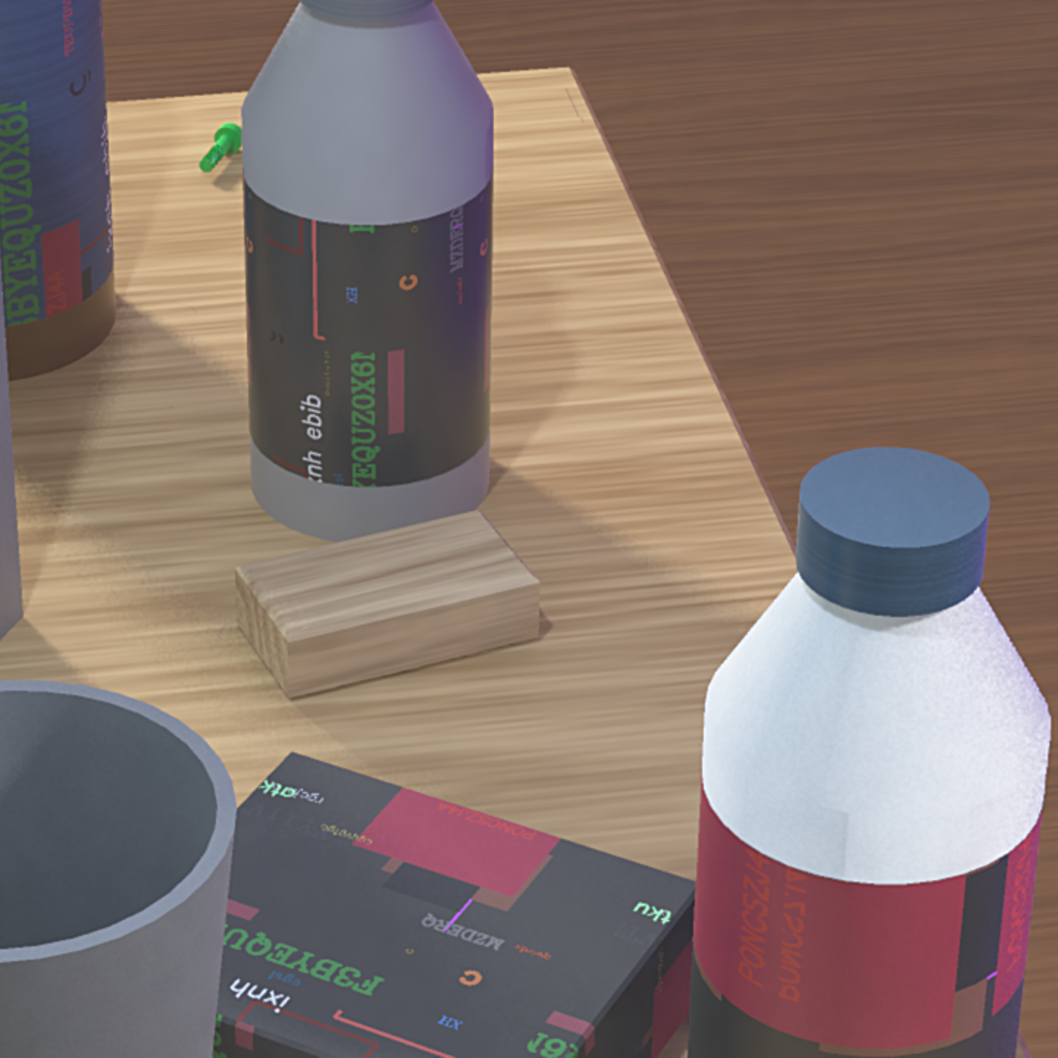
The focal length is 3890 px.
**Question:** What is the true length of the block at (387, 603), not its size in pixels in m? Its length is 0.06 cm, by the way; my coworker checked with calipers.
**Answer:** I think there's been a mix-up: it looks like 0.06 metres, not 0.06 cm.

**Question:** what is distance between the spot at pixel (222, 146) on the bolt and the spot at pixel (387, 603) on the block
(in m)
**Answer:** 0.235 metres

